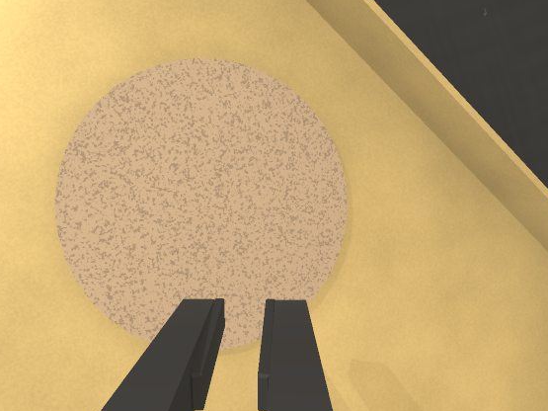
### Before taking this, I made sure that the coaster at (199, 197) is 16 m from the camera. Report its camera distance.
That 16 m doesn't fit this picture. I'd estimate 16 cm.

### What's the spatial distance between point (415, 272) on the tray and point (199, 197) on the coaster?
About 8 cm

